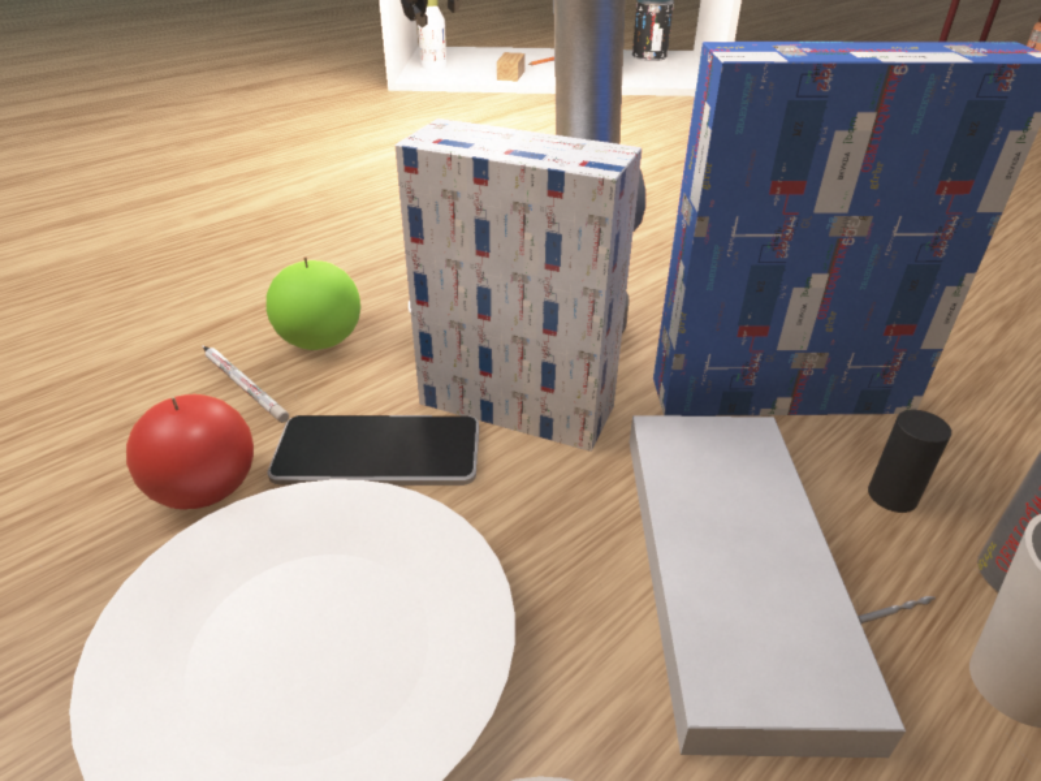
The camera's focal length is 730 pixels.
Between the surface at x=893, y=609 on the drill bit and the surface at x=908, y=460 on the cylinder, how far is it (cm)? 10.5
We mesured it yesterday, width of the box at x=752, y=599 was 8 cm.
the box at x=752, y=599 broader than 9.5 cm No.
